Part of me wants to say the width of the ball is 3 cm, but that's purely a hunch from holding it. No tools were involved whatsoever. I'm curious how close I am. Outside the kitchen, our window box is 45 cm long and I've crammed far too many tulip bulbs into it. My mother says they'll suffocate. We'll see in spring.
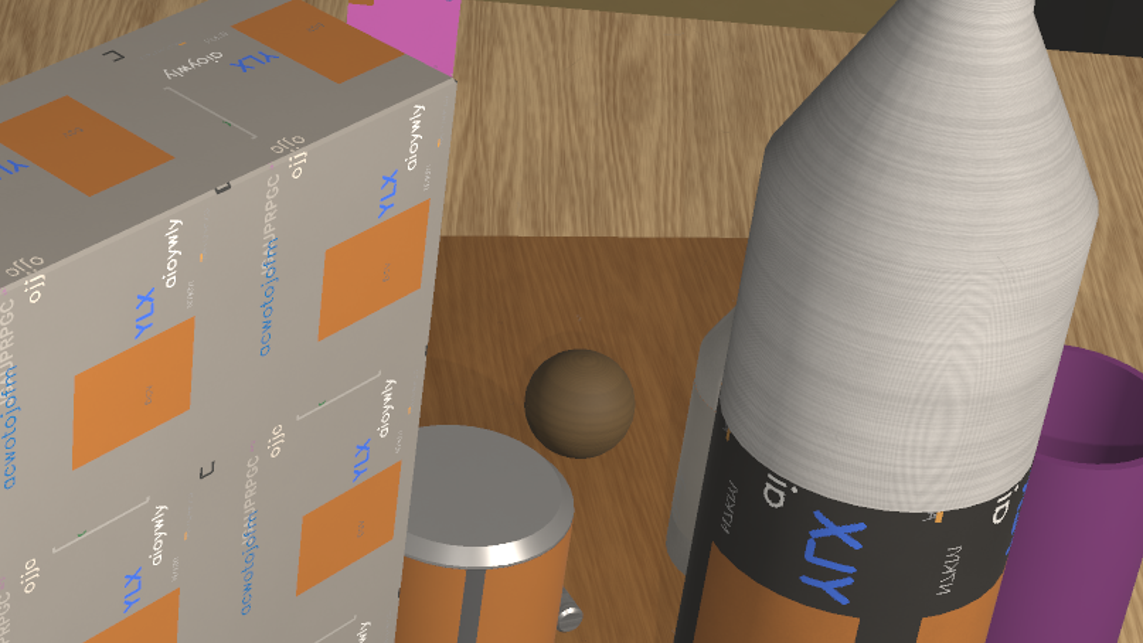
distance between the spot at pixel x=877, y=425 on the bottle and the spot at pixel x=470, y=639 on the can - 13 cm
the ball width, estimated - 4 cm
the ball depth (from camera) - 102 cm
